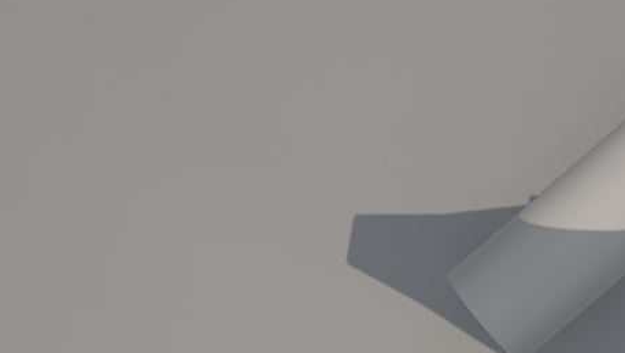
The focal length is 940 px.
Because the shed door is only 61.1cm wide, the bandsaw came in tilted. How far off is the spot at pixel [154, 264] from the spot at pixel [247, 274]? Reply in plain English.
About 2.2cm.

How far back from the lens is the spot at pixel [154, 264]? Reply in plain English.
That's 20.8cm.

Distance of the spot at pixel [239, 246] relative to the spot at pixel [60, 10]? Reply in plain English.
Just about 7.4cm.

